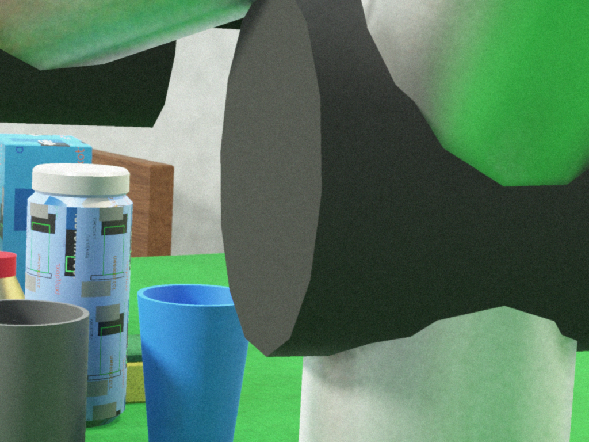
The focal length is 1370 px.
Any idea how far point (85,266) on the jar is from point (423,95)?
Approximately 50 cm

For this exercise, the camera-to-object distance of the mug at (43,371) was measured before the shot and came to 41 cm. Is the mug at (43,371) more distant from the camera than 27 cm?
Yes

